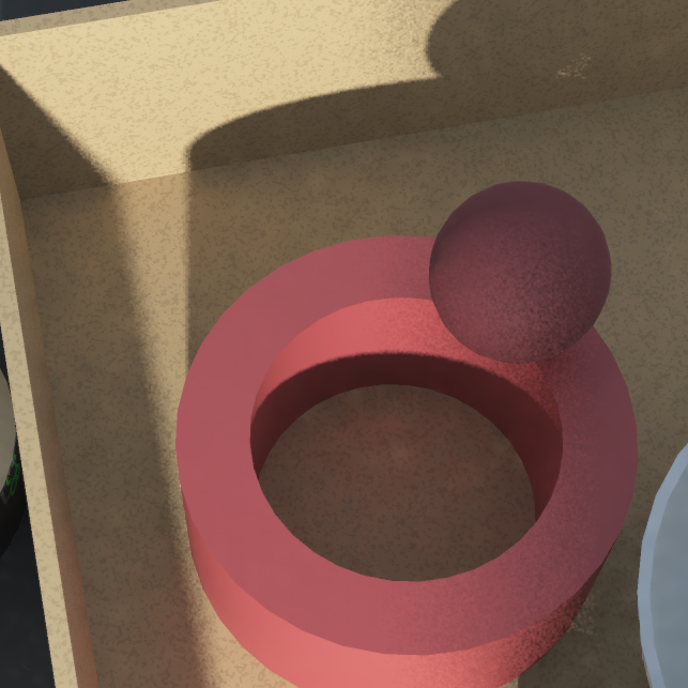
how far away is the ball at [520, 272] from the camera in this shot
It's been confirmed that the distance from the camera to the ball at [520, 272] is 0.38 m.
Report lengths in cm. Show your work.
Distance from the camera = 38.0 cm (your figure)
No estimate is needed, so the answer is 38.0 cm.
